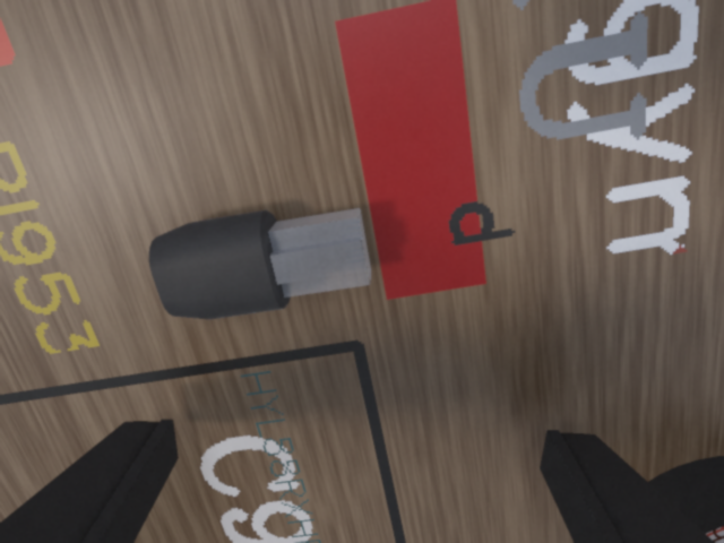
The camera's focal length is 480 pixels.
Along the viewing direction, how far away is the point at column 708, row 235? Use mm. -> 84
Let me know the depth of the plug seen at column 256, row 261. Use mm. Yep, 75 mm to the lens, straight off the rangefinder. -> 75
